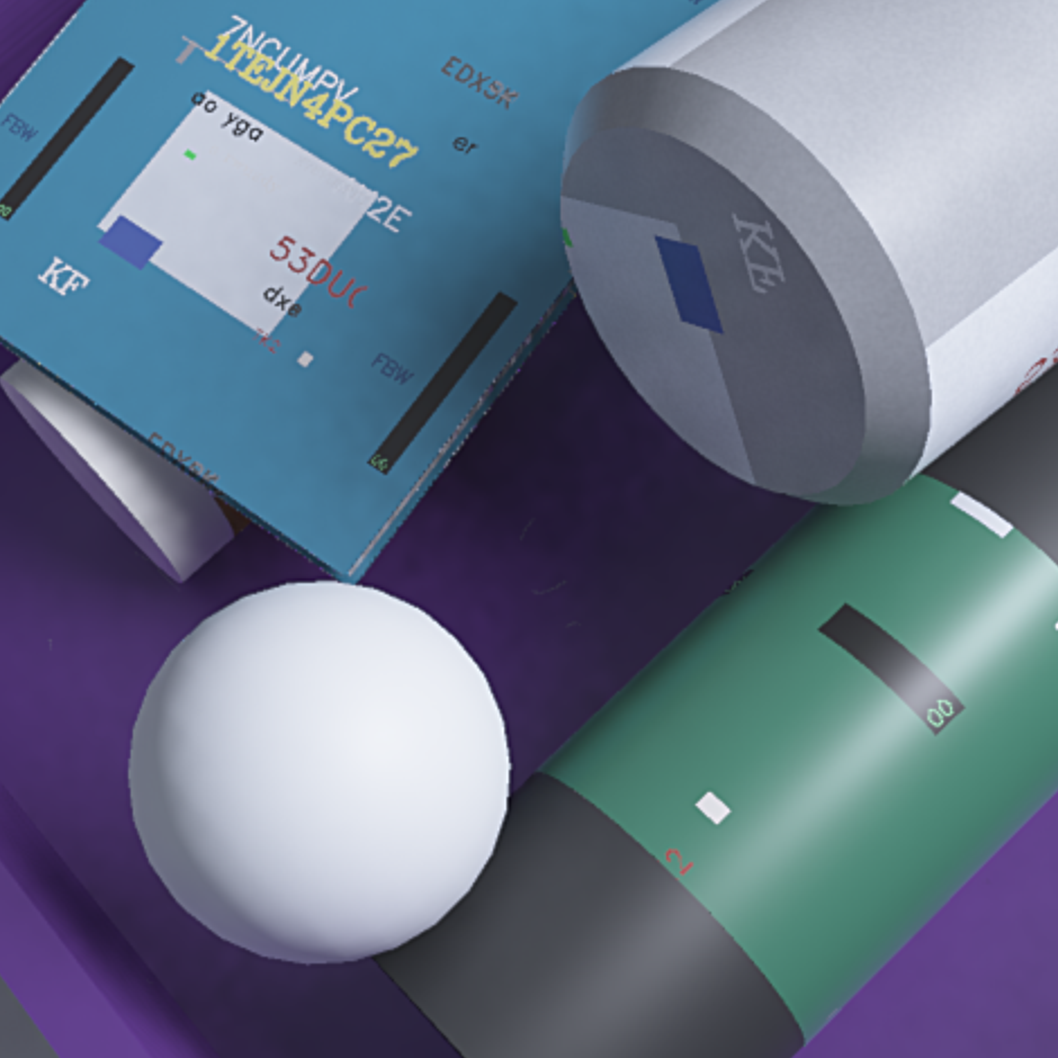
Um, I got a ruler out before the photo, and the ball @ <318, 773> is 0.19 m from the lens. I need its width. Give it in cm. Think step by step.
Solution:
Distance ≈ 19.0 cm (given)
Edges: (184, 906), (453, 637)
Size in pixels = √((453 - 184)² + (906 - 637)²) = 380 px
Focal length ≈ 1660 px
Physical size = distance · size in pixels / focal length = 19.0 · 380 / 1660 = 4.3 cm
